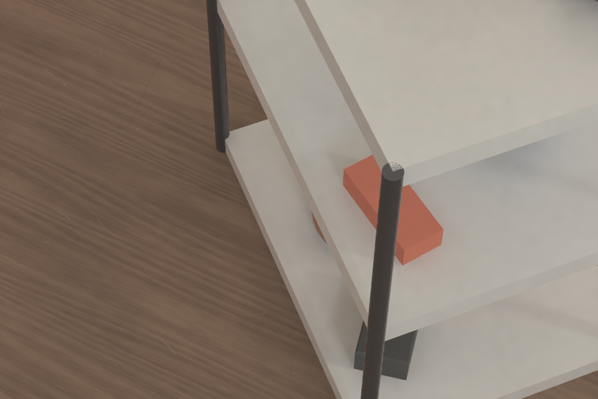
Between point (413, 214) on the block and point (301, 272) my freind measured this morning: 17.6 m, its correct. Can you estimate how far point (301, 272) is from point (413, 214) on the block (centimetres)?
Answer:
Roughly 17.6 centimeters. The 17.6 m figure must have the wrong number or unit.
